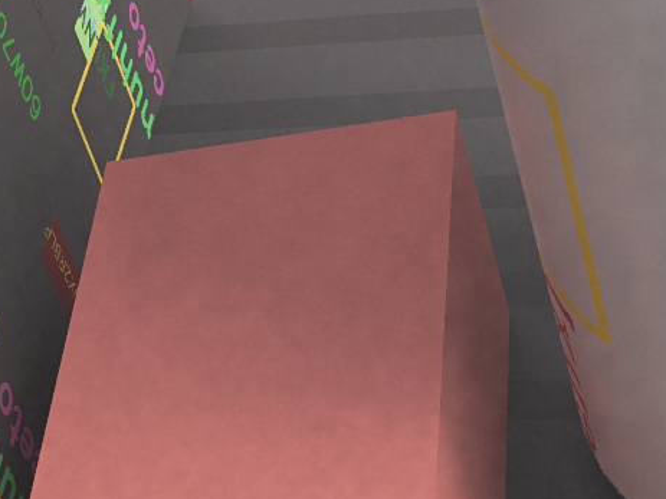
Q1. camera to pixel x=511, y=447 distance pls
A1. roughly 0.272 m

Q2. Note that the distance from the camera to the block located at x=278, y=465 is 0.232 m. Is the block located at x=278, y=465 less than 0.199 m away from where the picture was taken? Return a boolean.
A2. false

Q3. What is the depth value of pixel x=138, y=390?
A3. roughly 0.246 m

